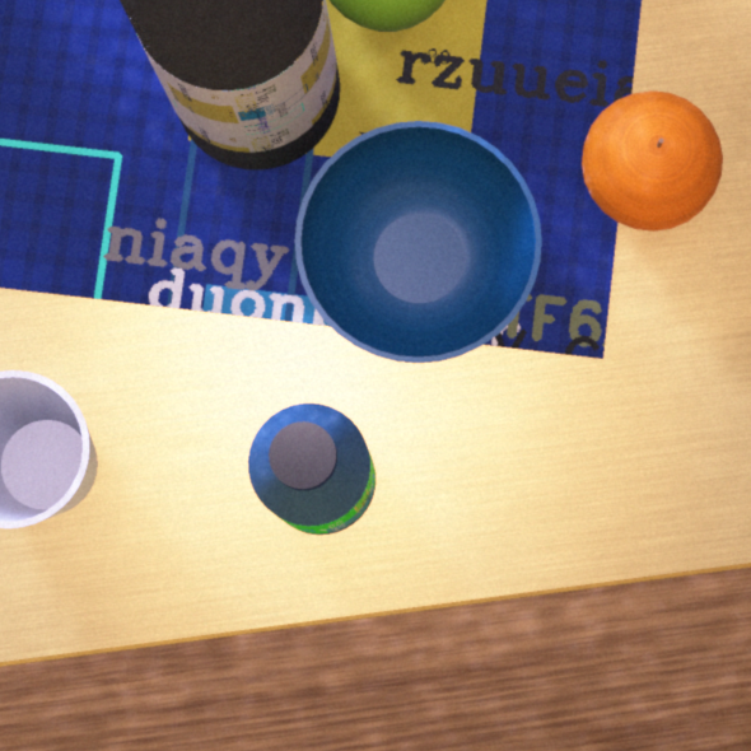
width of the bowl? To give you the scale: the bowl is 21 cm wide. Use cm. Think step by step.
Actual size ≈ 21.0 cm (given)
There's nothing to calculate: the width is 21.0 cm.
